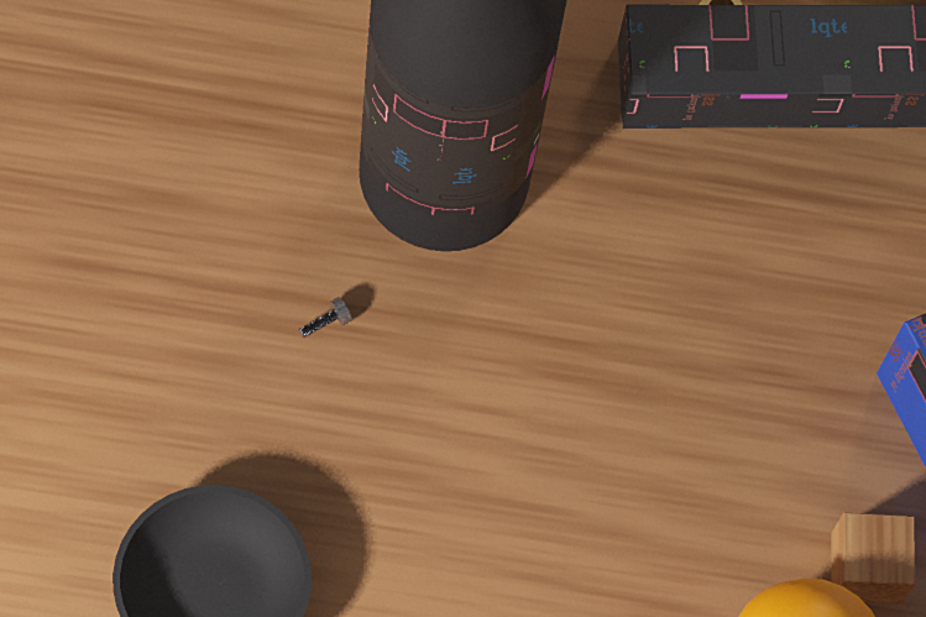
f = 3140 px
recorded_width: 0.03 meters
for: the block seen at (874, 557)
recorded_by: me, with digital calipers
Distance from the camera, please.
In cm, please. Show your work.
Actual size = 3.0 cm (your figure)
Endpoints: (832, 558), (914, 558)
Size in pixels = 914 - 832 = 82 px
Depth = focal length * actual size / size in pixels = 3140 * 3.0 / 82 = 114.9 cm
